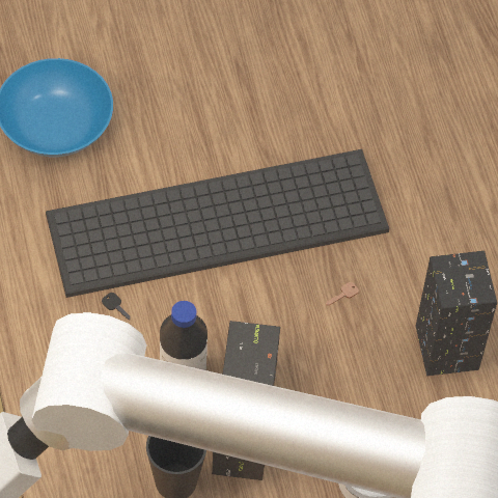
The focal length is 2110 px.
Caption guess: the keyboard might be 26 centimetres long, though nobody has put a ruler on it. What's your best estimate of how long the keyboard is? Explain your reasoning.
Depth ~ 276.5 cm
Opposite edges: (56, 254), (376, 190)
Span in pixels = sqrt((376 - 56)**2 + (254 - 190)**2) = 326 px
True span = depth * span in pixels / focal length = 276.5 * 326 / 2110 = 42.7 cm
